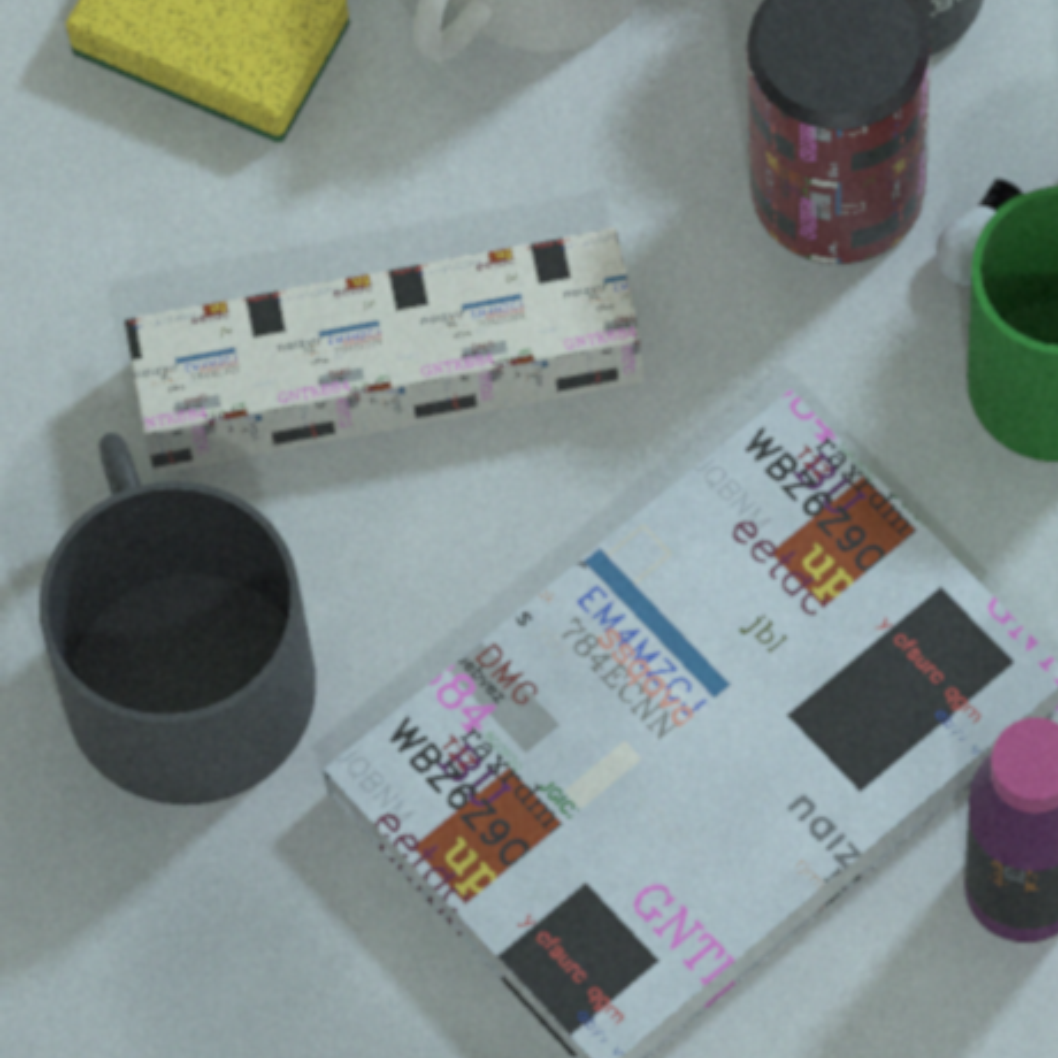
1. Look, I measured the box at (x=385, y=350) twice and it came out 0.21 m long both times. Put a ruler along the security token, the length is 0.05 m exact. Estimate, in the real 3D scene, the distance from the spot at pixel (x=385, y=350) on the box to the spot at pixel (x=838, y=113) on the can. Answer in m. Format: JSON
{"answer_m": 0.22}
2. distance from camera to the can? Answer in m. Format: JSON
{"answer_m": 2.73}
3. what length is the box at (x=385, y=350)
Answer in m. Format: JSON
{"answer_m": 0.21}
